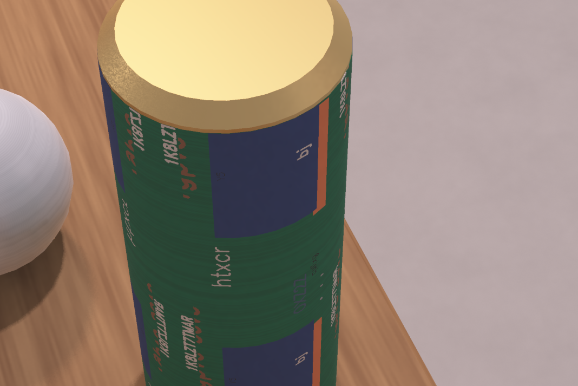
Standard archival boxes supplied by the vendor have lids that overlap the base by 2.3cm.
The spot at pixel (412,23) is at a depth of 137.8cm.
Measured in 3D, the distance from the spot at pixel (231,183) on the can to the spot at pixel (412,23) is 113.9cm.
